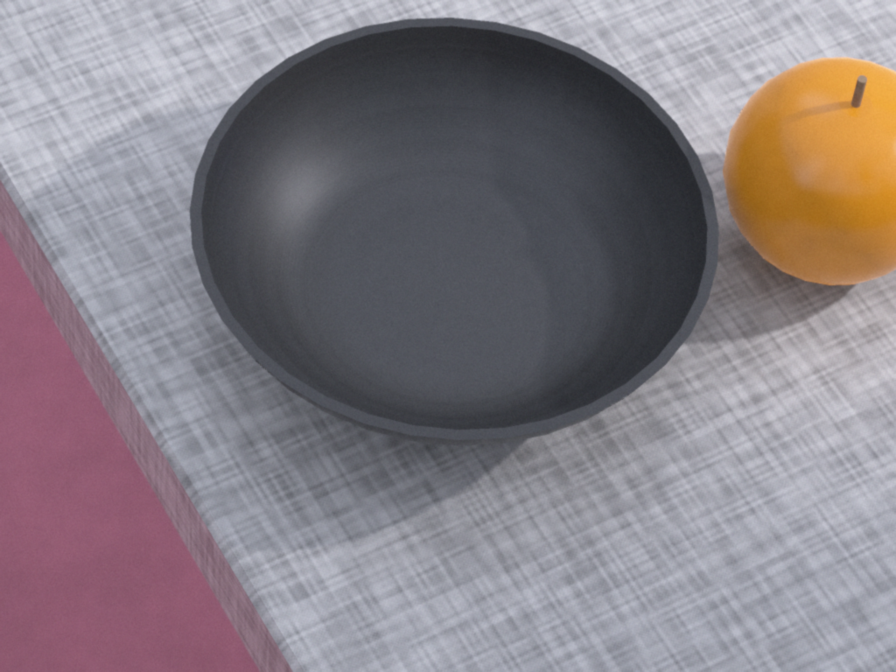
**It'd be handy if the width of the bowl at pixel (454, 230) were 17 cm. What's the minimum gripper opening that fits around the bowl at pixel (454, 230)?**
13.6 cm

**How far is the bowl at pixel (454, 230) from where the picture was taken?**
87.9 cm

